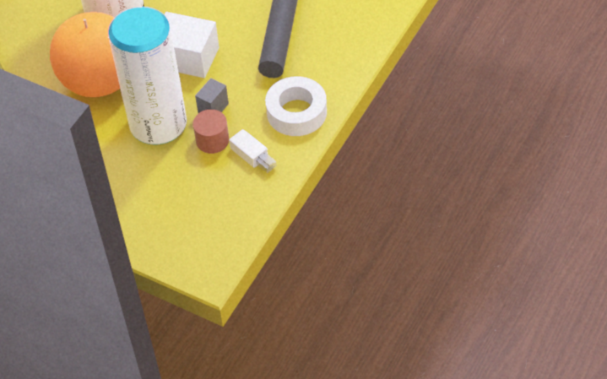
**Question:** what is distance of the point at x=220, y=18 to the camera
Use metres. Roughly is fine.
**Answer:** 1.4 metres.

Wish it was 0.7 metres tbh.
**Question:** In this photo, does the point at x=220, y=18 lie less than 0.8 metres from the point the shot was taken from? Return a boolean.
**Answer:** False

